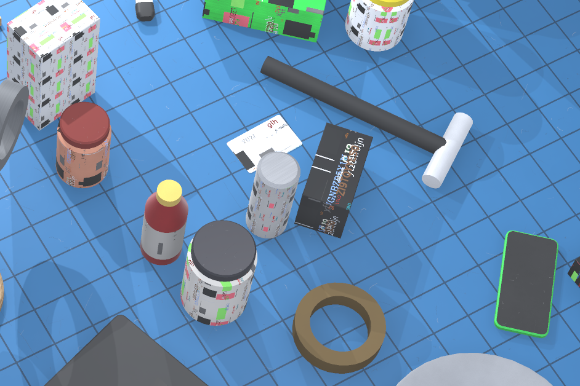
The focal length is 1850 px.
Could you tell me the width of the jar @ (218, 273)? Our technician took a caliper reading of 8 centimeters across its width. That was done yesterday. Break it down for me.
Physical span ~ 8.0 cm (from the question)
There's nothing to calculate: the width is 8.0 cm.
